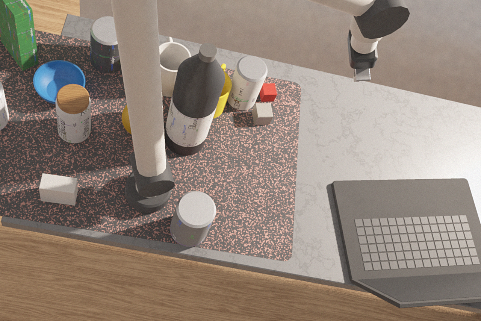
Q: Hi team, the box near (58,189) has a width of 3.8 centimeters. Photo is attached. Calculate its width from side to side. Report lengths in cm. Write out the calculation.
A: Real size ≈ 3.8 cm (from the question)
No estimate is needed, so the answer is 3.8 cm.
